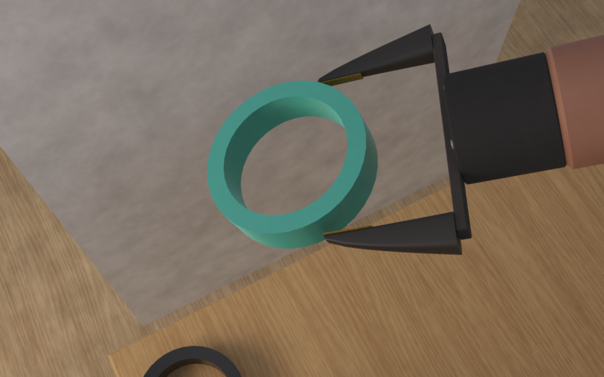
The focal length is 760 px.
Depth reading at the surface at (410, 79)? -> 106.9cm.
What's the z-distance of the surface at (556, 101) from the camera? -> 36.8cm.
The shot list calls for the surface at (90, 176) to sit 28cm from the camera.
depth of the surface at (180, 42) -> 74.7cm.
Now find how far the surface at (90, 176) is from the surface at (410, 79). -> 46.3cm.
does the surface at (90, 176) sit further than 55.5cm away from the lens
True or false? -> True.
